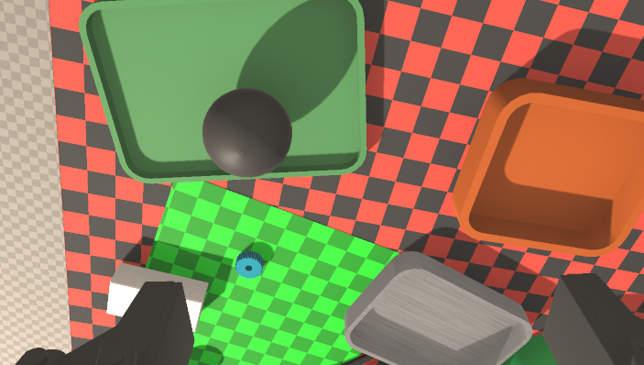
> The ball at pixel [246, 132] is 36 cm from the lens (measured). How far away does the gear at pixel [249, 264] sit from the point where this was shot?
approx. 50 cm
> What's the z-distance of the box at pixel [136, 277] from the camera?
approx. 50 cm
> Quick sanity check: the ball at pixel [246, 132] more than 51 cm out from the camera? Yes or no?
no
